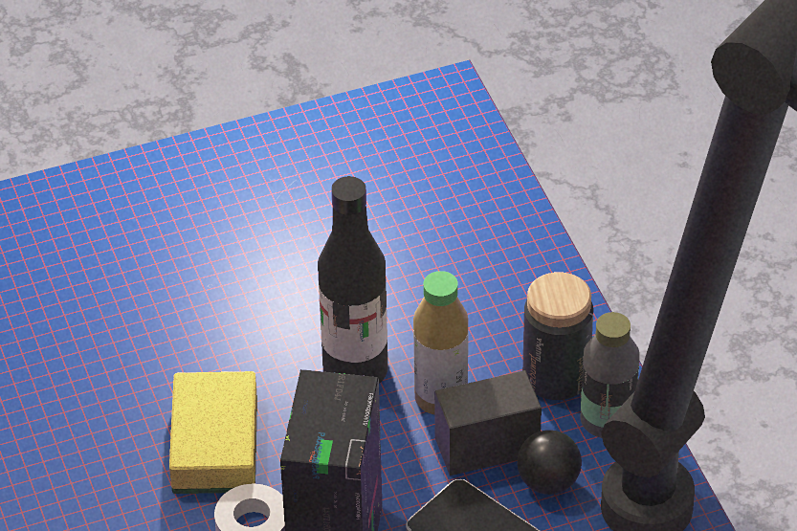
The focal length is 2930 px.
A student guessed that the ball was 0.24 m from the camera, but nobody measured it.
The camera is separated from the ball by 2.55 m.
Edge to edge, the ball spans 0.06 m.
